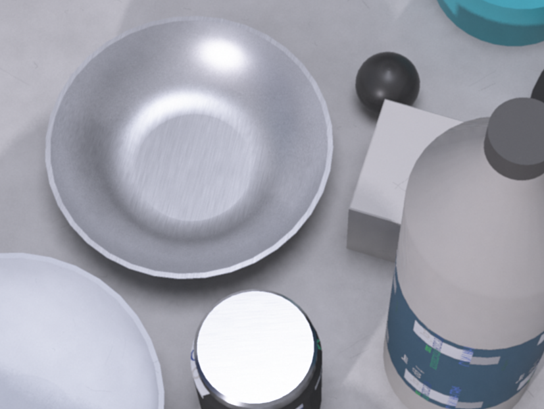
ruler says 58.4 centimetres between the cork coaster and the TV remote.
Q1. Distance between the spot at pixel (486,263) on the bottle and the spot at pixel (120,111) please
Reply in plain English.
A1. From the spot at pixel (486,263) on the bottle to the spot at pixel (120,111) it is 35.9 centimetres.

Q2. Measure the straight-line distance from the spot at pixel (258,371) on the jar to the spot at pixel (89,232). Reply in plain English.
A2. The distance from the spot at pixel (258,371) on the jar to the spot at pixel (89,232) is 16 centimetres.

